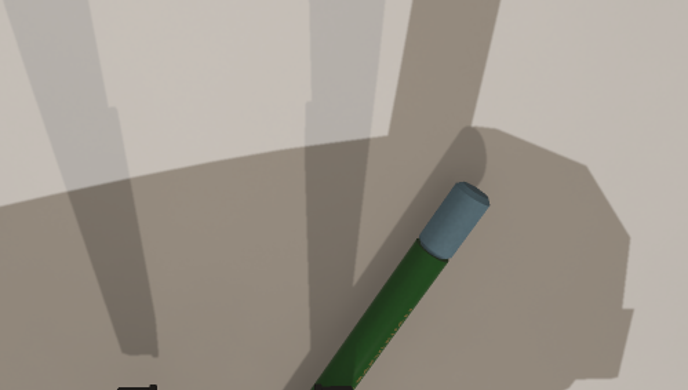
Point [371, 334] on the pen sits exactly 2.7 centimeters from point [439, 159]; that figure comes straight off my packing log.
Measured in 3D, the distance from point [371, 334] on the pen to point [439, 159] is 2.7 centimeters.
